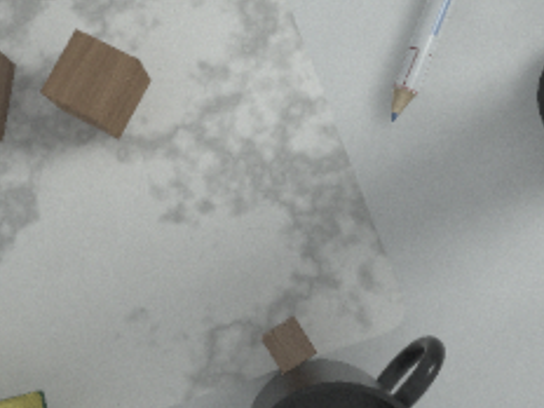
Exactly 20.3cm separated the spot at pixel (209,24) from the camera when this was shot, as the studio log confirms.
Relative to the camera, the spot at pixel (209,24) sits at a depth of 20.3cm.
